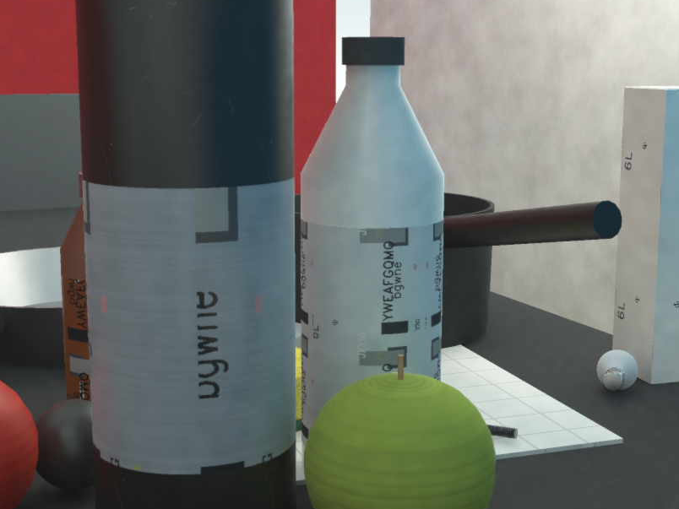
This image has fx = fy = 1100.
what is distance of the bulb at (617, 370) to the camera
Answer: I'd say 67.3 centimetres.
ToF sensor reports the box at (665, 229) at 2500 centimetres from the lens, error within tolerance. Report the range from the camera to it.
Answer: That 2500 centimetres doesn't fit this picture. I'd estimate 68.6 centimetres.
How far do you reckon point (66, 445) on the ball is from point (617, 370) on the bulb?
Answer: ~34.1 centimetres
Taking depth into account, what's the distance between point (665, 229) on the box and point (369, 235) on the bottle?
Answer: ~26.6 centimetres
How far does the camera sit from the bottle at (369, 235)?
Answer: 50 centimetres, roughly.
